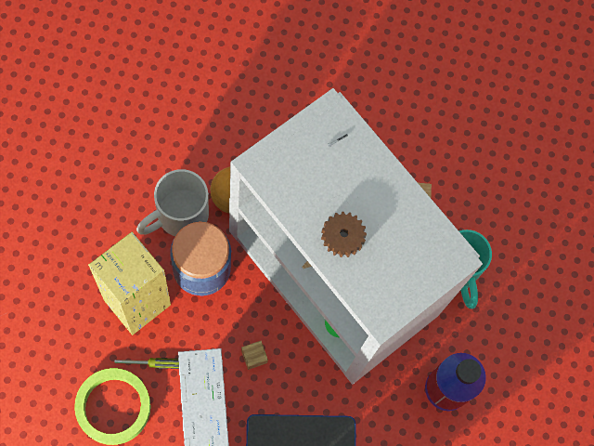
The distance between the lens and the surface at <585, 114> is 1.7 m.
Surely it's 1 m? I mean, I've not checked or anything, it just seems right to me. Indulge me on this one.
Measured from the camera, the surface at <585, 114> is 1.7 m away.
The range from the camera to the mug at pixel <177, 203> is 1.6 m.
